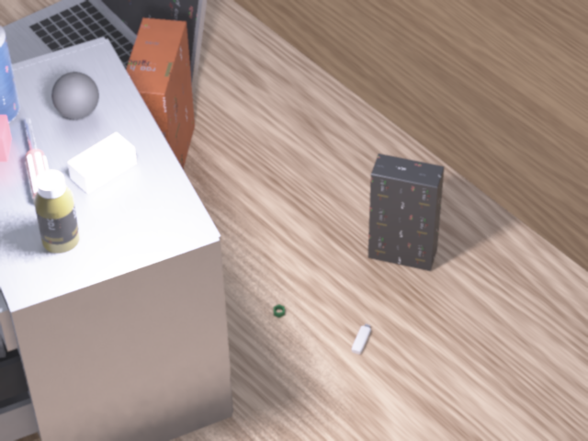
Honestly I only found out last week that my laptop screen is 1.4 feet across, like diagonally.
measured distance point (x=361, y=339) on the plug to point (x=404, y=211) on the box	0.6 feet
